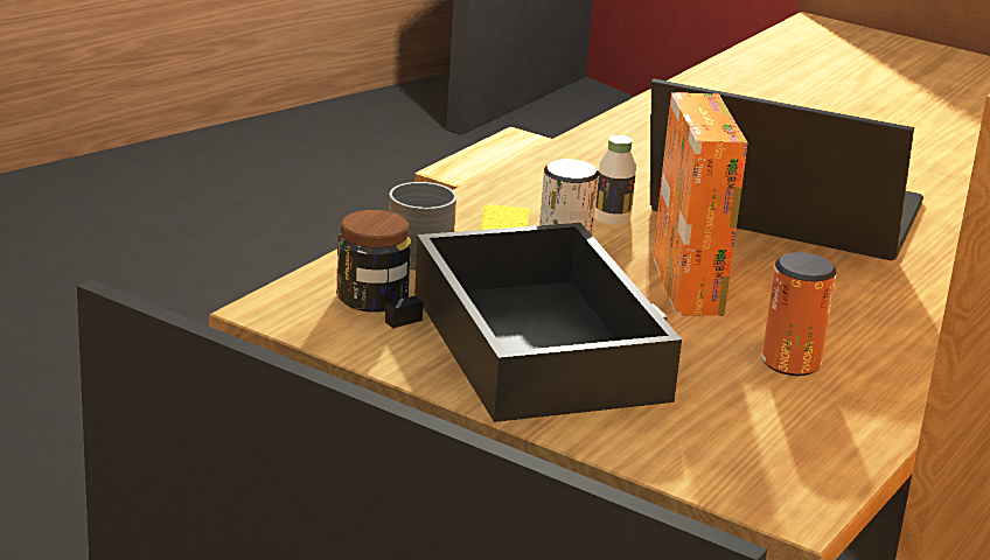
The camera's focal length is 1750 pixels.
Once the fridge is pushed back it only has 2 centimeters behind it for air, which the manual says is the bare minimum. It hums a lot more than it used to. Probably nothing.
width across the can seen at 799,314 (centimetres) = 6
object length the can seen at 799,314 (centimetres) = 13
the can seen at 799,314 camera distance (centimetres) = 188
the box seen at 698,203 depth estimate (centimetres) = 197
